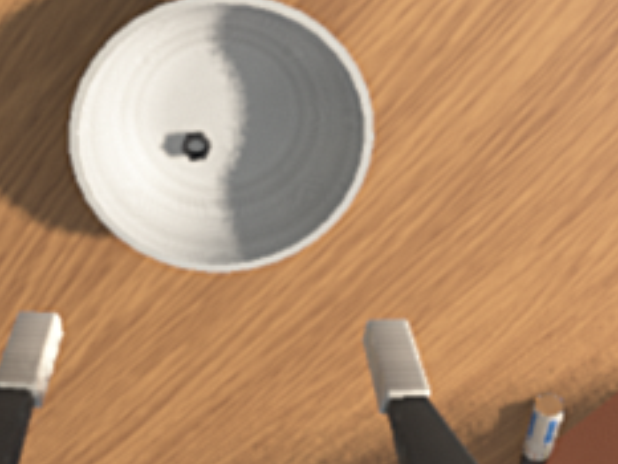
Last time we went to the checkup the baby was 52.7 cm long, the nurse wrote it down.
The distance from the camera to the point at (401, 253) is 27.4 cm.
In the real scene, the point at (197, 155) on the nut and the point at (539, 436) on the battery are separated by 26.8 cm, point to point.
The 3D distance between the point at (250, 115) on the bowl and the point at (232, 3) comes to 5.3 cm.
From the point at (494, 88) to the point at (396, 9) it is 5.4 cm.
